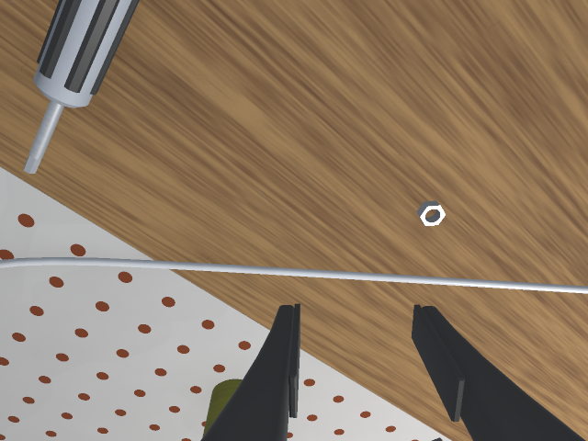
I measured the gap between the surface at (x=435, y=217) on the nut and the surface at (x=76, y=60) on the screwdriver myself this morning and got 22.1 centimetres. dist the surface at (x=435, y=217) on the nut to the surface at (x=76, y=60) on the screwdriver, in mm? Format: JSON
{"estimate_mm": 221}
